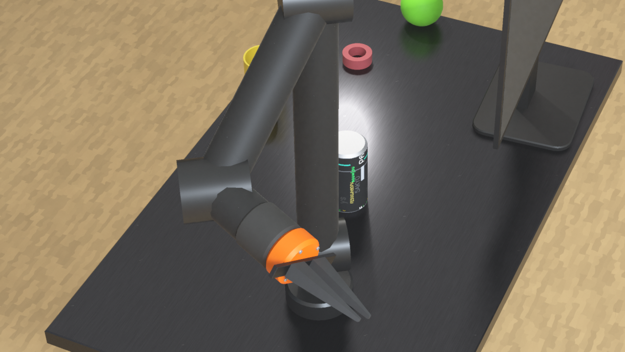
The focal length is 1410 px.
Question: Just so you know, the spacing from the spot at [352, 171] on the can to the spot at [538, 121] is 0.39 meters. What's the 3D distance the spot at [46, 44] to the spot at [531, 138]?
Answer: approx. 1.83 meters

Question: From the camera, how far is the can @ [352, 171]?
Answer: approx. 2.21 meters

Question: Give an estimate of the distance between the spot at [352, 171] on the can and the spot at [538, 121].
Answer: 0.39 meters

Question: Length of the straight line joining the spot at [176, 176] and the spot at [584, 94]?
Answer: approx. 0.72 meters

